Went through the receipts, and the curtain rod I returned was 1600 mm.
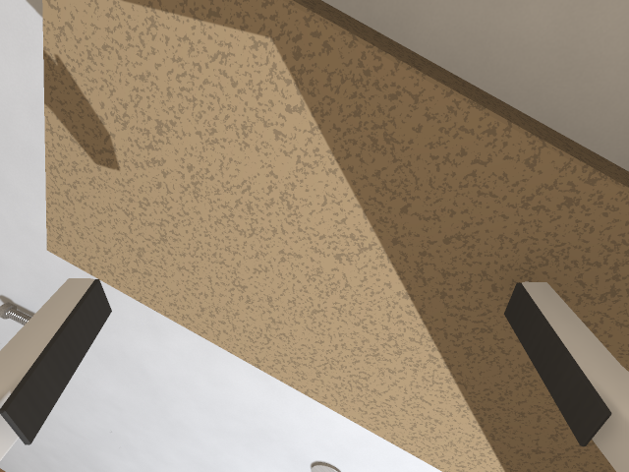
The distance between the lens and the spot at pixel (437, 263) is 103 mm.
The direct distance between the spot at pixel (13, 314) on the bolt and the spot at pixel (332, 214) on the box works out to 232 mm.
